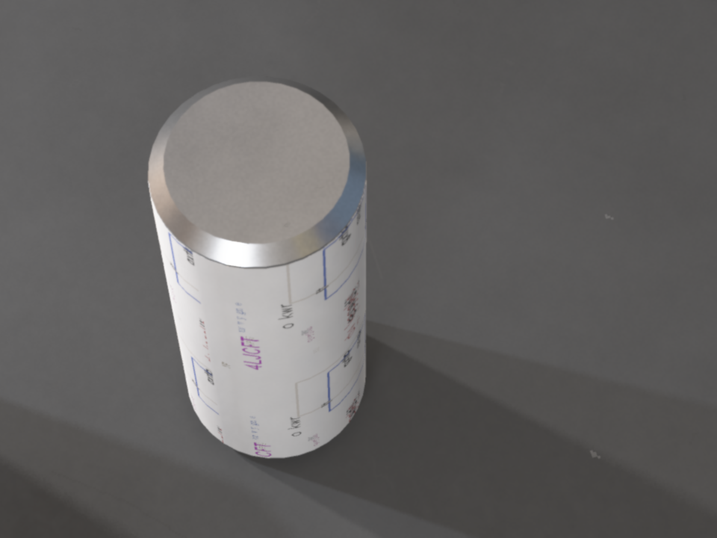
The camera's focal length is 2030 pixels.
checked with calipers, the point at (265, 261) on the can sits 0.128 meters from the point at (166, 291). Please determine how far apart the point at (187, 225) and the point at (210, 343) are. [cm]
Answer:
4.9
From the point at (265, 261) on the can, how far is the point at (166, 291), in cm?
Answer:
12.8
